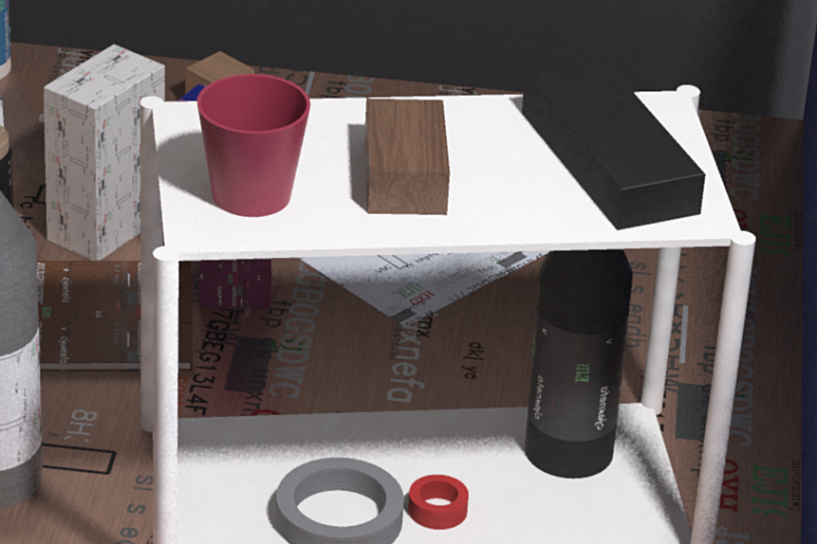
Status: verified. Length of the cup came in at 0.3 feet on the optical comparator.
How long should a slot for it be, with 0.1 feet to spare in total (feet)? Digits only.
0.4
